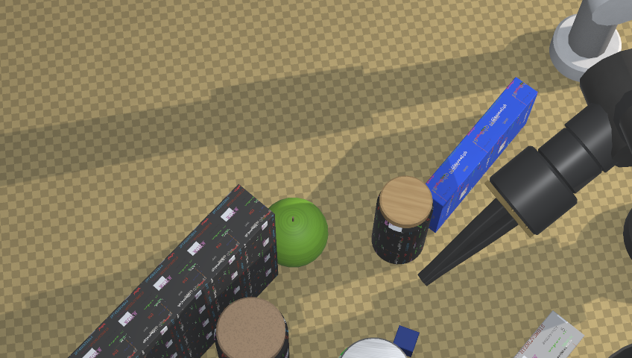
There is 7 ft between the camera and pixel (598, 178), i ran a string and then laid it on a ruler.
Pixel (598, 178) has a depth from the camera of 7 ft.
